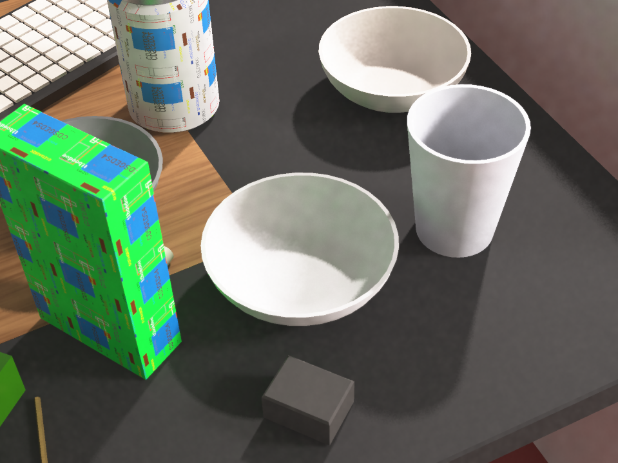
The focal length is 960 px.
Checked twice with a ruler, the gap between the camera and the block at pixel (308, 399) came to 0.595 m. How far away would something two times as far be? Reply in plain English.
Going by the figure you gave, it's 1.19 m.
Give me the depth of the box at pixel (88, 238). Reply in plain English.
Depth: 0.554 m.
